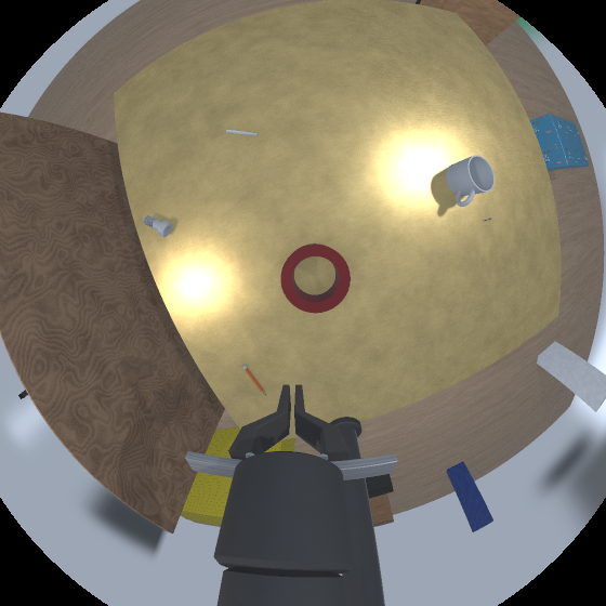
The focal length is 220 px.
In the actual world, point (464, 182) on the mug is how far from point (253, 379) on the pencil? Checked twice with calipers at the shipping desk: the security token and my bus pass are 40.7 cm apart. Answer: 58.5 cm.
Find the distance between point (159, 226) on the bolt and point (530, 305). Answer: 94.7 cm.
